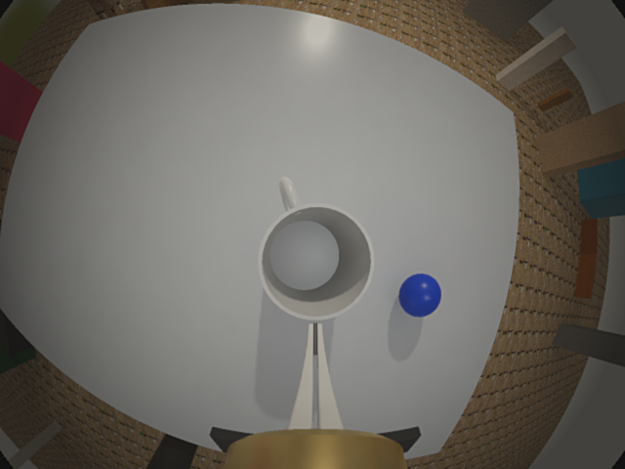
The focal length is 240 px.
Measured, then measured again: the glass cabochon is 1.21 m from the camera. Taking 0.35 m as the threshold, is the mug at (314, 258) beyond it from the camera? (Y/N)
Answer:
N
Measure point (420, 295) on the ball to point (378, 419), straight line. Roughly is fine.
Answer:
around 0.23 m
